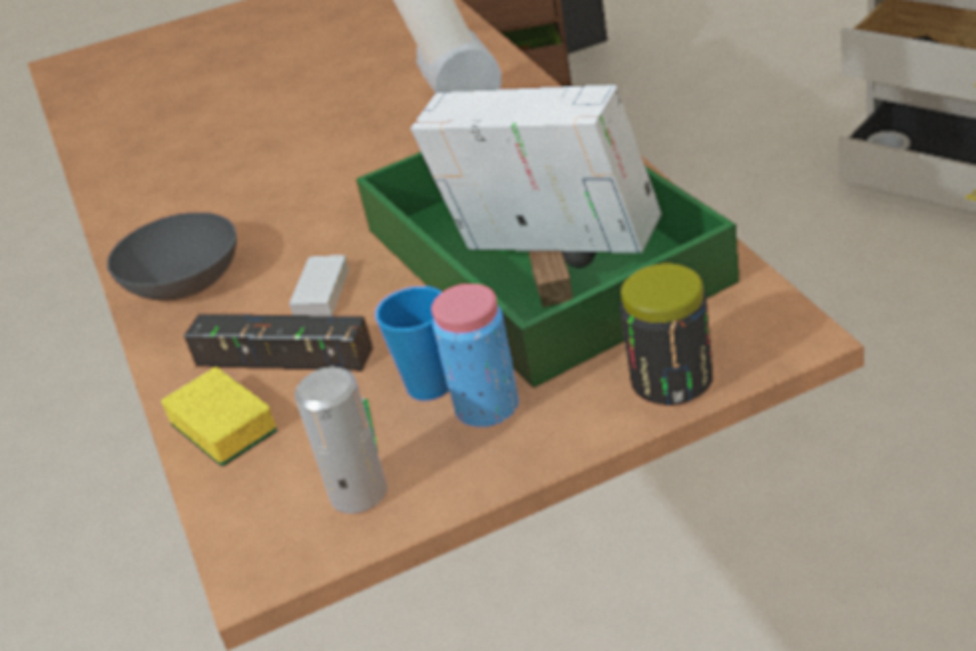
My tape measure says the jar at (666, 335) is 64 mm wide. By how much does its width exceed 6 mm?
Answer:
58 mm
